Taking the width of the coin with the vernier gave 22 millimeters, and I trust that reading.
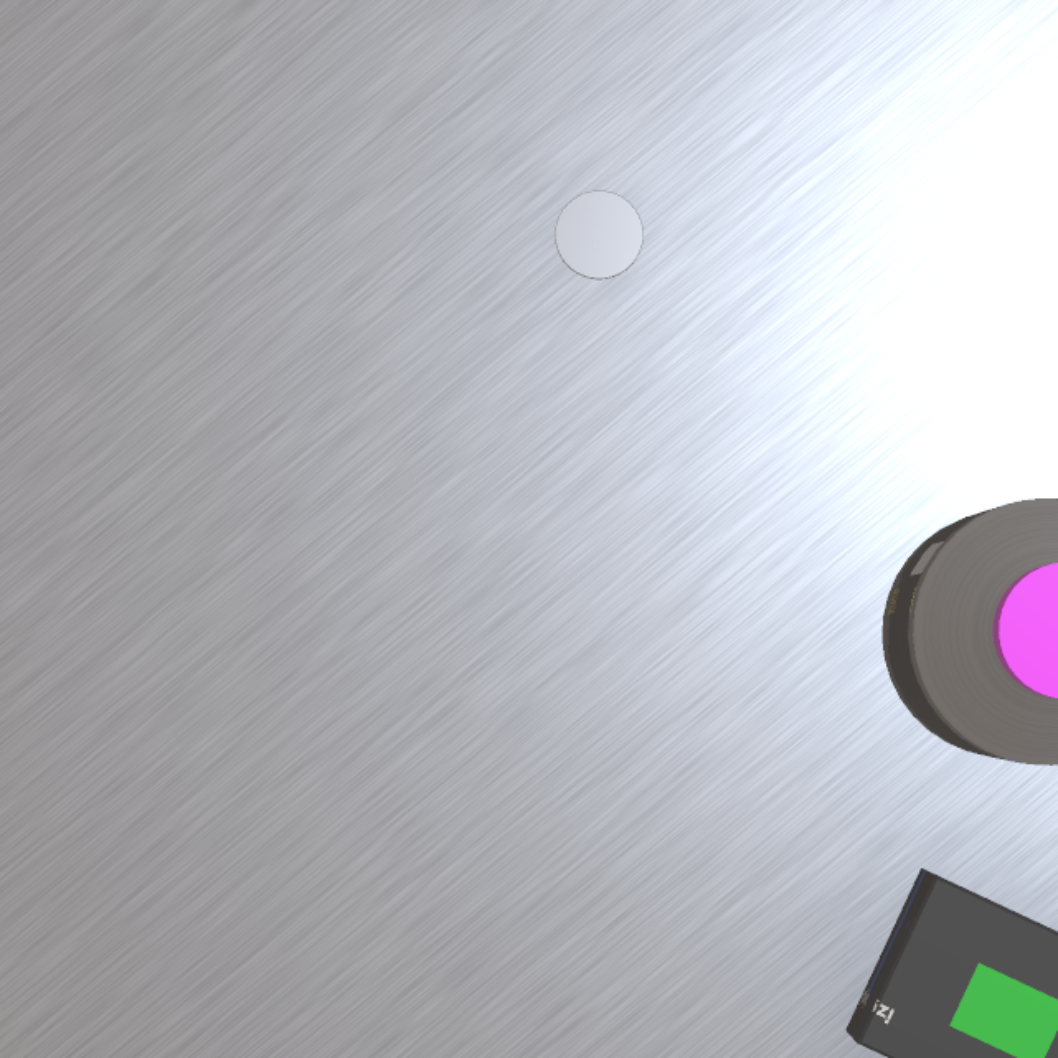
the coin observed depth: 1146 millimeters.
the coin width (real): 22 millimeters.
